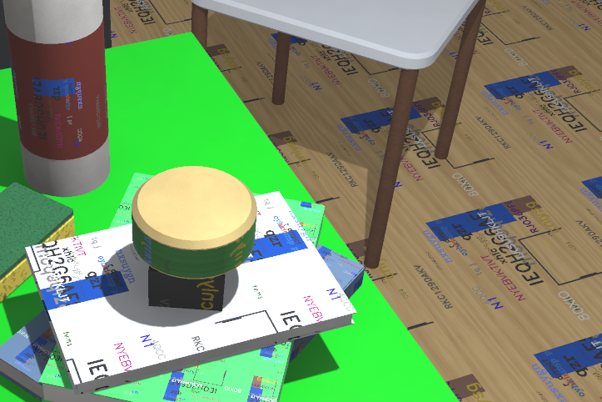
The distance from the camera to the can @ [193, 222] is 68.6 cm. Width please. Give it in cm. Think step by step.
Depth: about 68.6 cm (from the question)
Opposite edges: (131, 222), (256, 222)
Span in the image = 256 - 131 = 125 px
Focal length: about 1030 px
Actual span = depth * span in the image / focal length = 68.6 * 125 / 1030 = 8.3 cm
